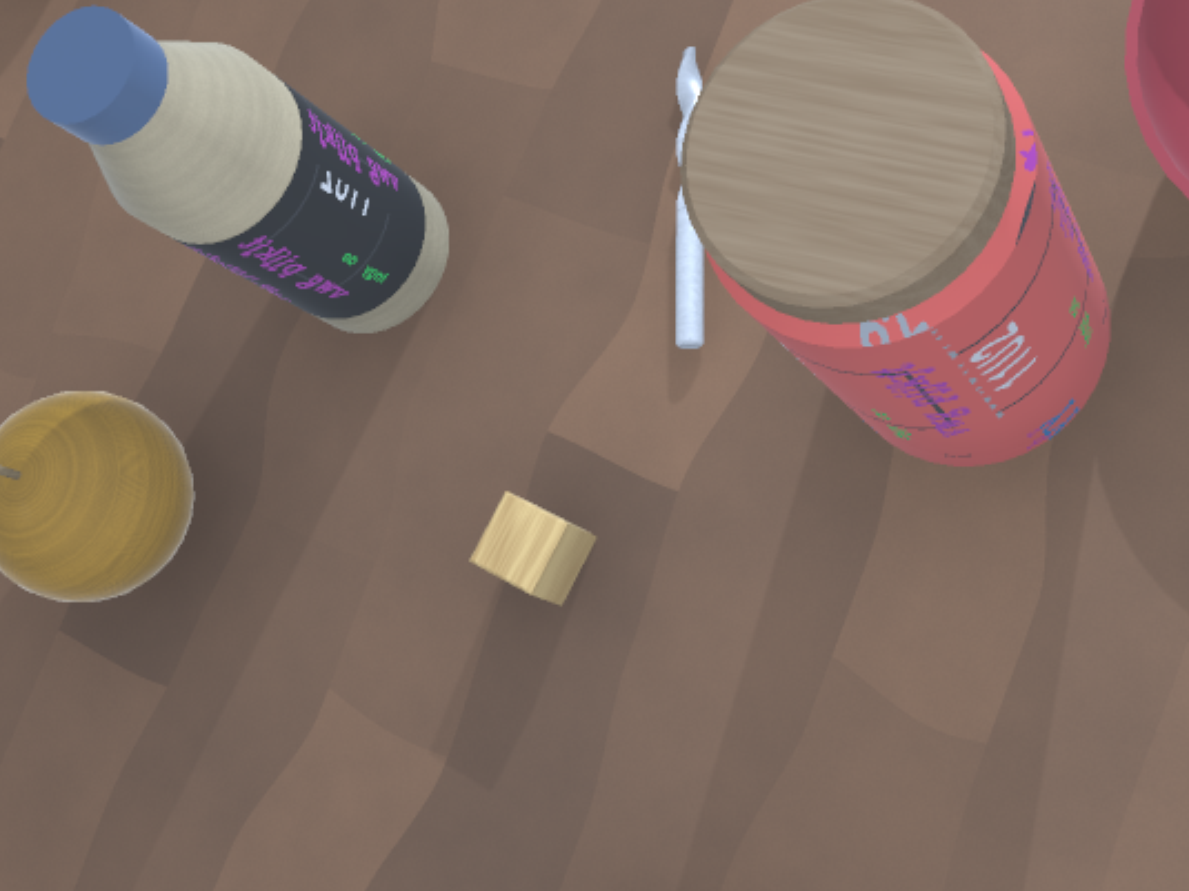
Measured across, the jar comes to 68mm.
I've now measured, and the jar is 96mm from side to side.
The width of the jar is 96mm.
